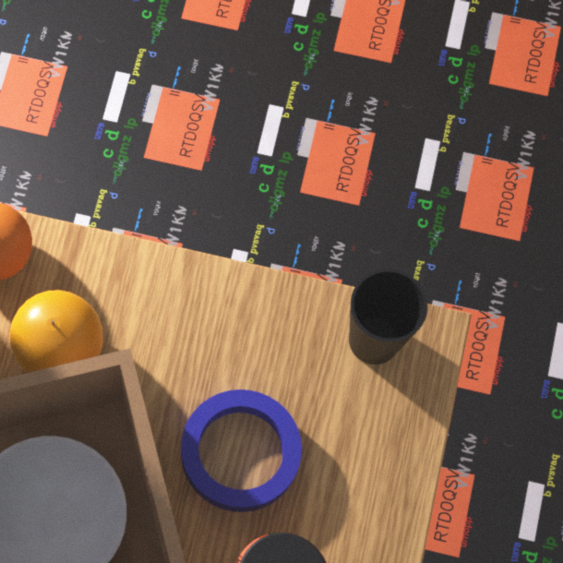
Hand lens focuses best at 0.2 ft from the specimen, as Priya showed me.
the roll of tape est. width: 0.3 ft
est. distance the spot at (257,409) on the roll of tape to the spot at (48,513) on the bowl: 0.7 ft
